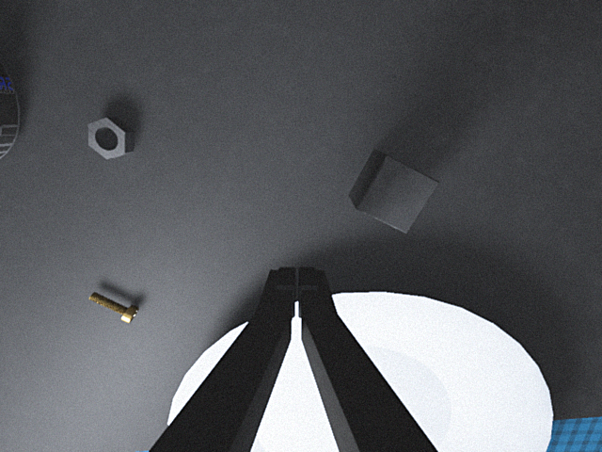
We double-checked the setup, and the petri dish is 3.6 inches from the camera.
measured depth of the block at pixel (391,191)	4.9 inches
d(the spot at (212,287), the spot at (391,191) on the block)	4.4 inches
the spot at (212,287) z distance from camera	6.7 inches
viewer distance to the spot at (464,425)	7.7 inches
